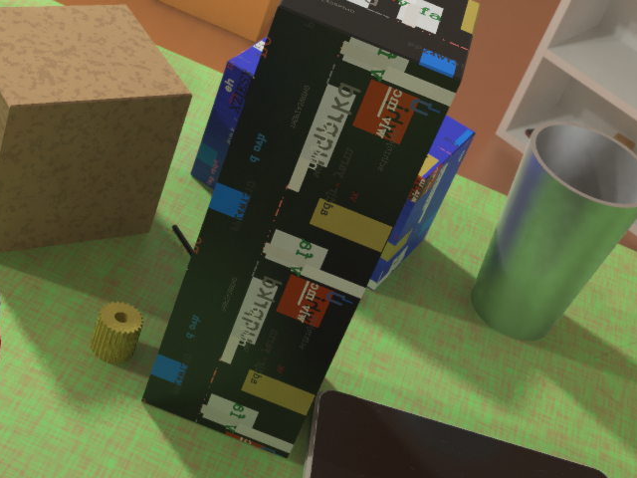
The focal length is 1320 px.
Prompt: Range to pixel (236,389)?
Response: Around 0.592 m

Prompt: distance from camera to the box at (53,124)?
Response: Around 0.614 m

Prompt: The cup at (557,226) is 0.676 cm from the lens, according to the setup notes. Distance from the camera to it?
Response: Roughly 0.676 m. The 0.676 cm figure must have the wrong number or unit.

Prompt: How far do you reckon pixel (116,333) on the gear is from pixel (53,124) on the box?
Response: Around 0.101 m

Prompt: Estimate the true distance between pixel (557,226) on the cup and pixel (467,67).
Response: Around 2.245 m

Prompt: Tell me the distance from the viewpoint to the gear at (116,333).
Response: Around 0.609 m

